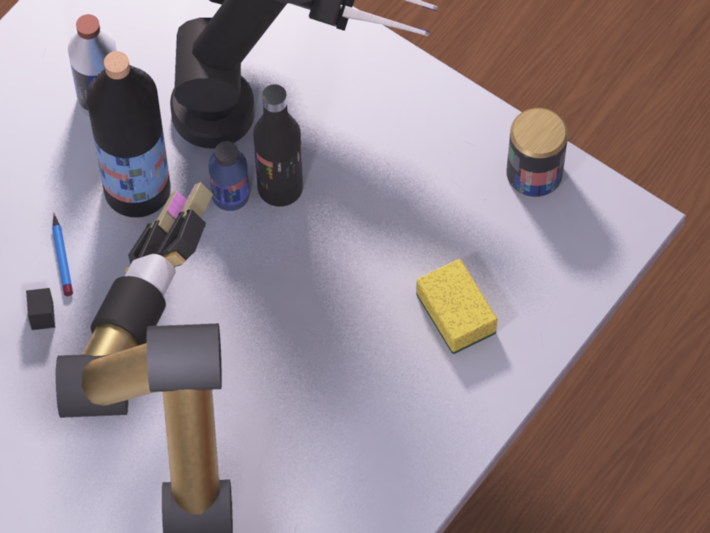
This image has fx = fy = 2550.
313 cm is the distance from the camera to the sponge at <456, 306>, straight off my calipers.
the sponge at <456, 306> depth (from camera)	313 cm
